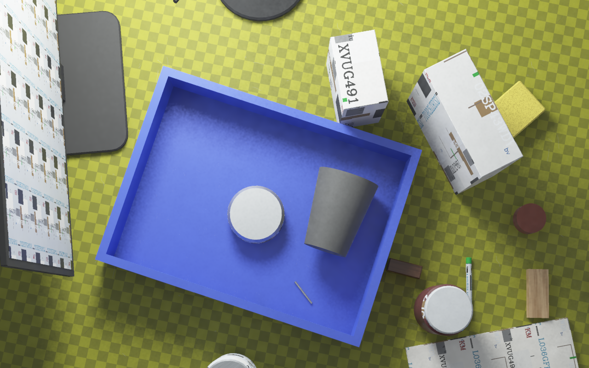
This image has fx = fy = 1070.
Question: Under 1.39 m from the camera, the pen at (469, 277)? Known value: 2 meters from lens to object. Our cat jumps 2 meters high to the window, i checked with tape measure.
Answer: No.

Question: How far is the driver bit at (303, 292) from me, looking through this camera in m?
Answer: 2

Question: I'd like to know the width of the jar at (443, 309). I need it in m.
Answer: 0.09

